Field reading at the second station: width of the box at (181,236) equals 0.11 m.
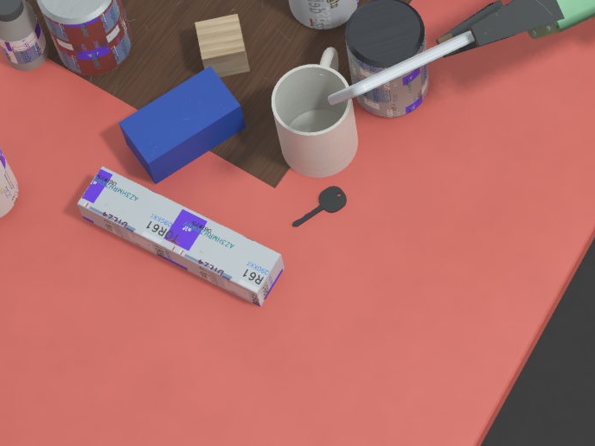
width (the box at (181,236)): 0.11 m
